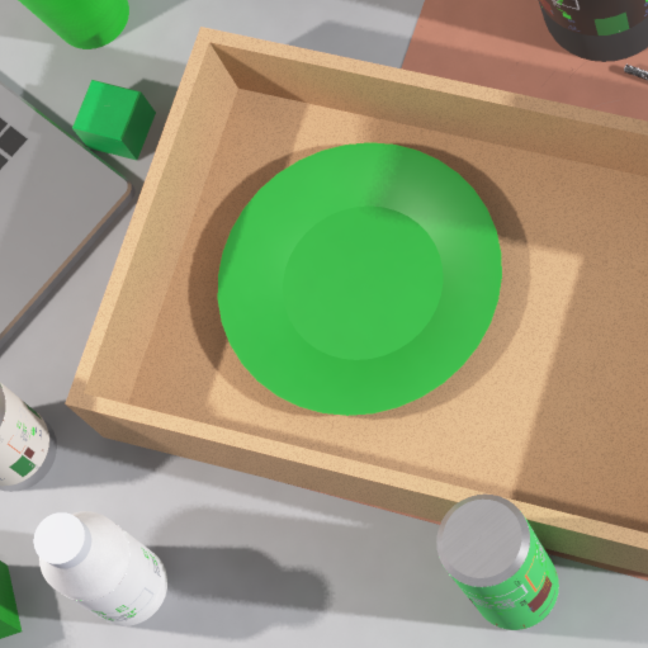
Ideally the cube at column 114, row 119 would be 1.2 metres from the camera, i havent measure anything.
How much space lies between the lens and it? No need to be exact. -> I'd estimate 1.5 metres.
